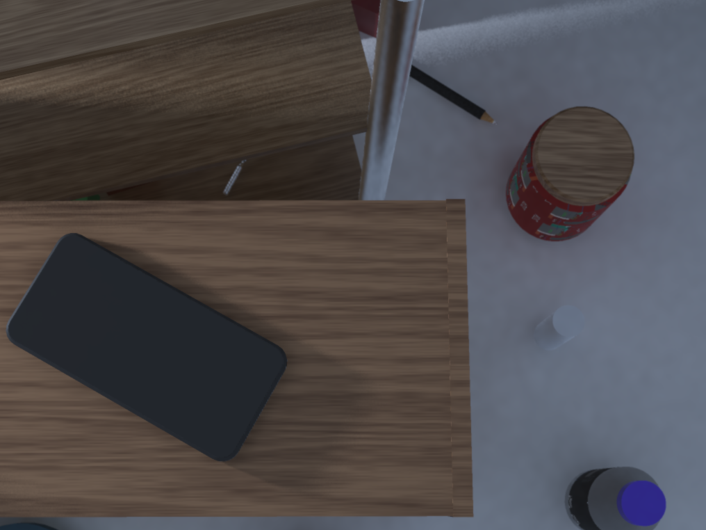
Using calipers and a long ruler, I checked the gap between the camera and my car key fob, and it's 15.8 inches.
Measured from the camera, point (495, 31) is 39.4 inches away.
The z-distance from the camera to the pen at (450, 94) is 38.6 inches.
